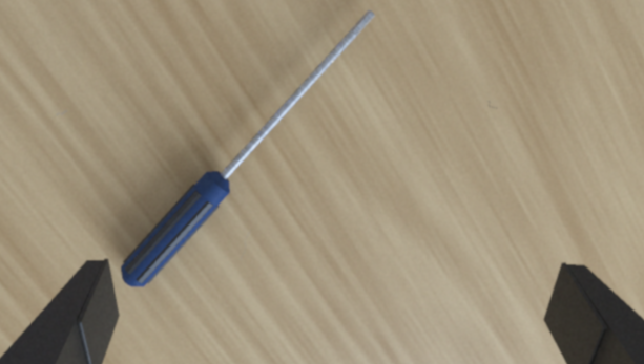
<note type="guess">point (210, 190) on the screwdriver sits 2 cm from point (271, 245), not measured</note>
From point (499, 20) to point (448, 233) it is 9 cm.
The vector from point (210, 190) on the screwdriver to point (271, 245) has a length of 4 cm.
